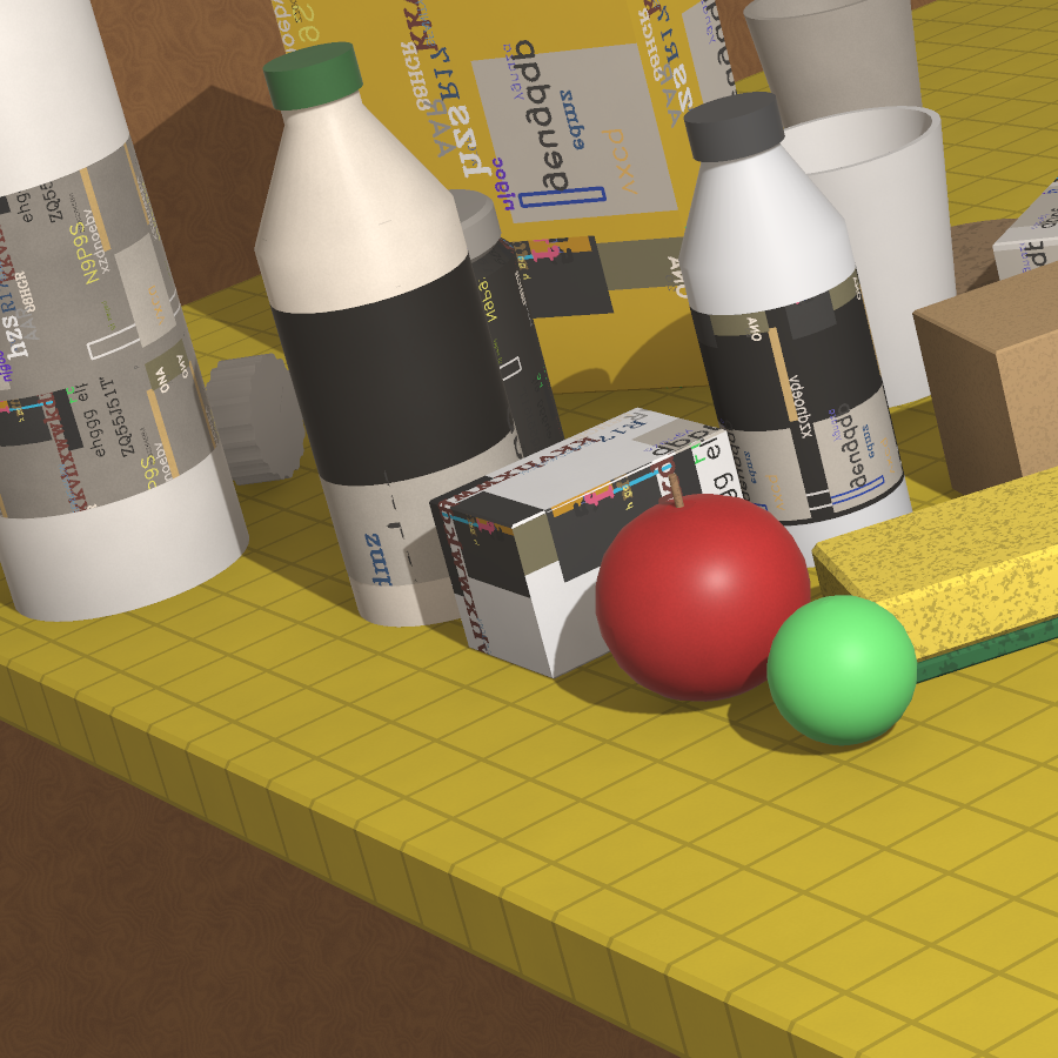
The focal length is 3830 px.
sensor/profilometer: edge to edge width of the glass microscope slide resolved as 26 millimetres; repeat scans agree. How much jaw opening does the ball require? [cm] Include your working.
Depth ~ 108.1 cm
Opposite edges: (768, 670), (916, 670)
Size in pixels = 916 - 768 = 148 px
Physical size = depth * size in pixels / focal length = 108.1 * 148 / 3830 = 4.2 cm
